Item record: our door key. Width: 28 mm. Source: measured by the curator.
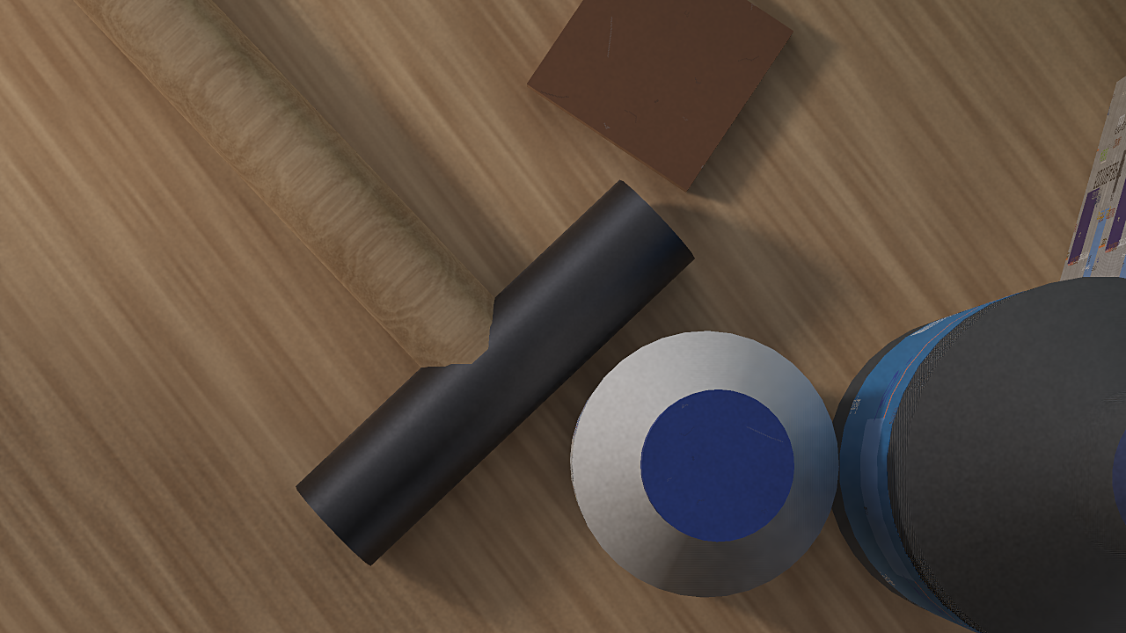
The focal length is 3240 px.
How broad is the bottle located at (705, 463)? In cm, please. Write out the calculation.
Depth ≈ 68.6 cm
Edge pixels: (611, 370), (799, 557)
Size in pixels = √((799 - 611)² + (557 - 370)²) = 265 px
True size = depth · size in pixels / focal length = 68.6 · 265 / 3240 = 5.6 cm
